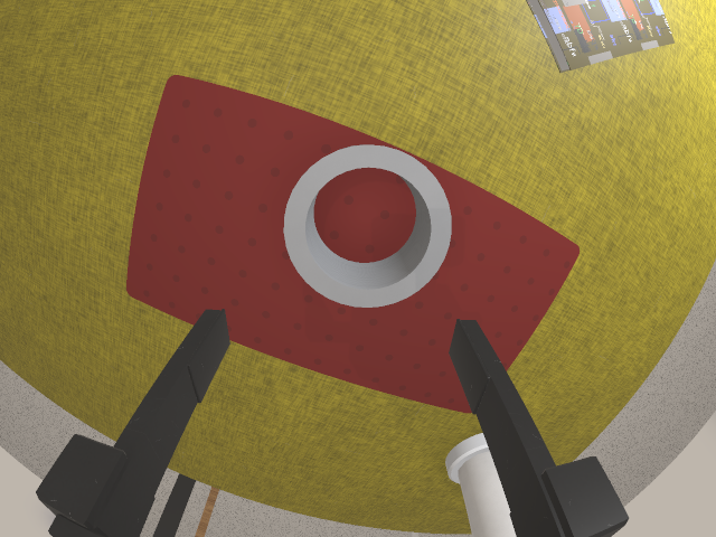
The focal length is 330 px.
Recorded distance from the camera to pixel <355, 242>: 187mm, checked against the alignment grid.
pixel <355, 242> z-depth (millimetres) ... 187
